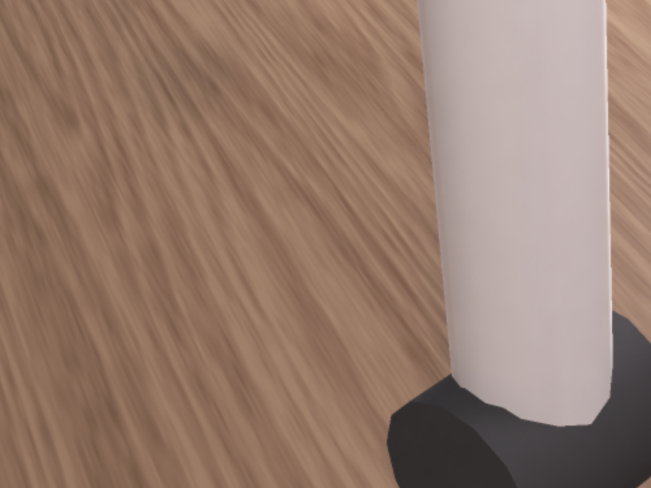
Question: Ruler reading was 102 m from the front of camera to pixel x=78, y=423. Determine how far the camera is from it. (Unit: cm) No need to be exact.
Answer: Roughly 102 centimeters. The 102 m figure must have the wrong number or unit.

